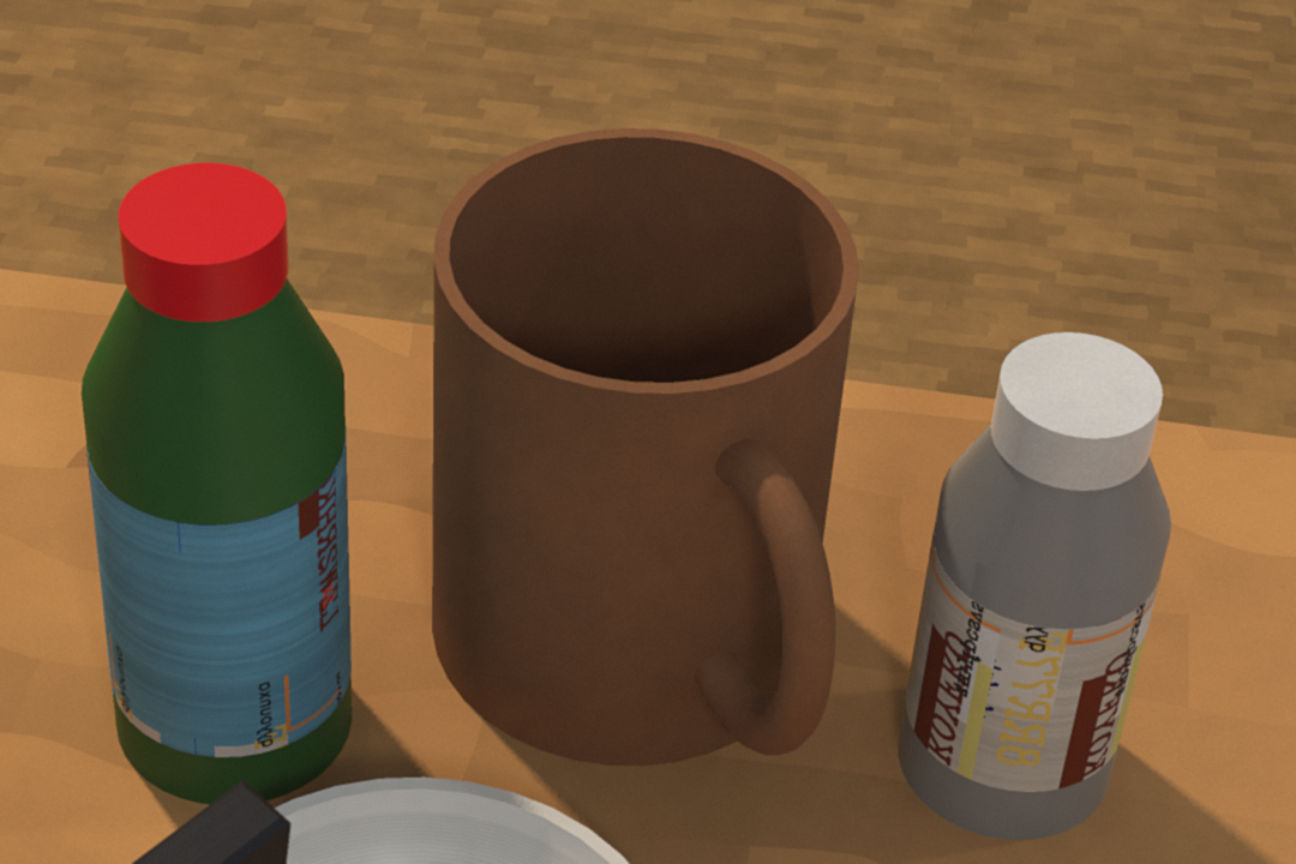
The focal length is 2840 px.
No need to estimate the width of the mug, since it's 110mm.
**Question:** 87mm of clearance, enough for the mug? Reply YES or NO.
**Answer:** NO

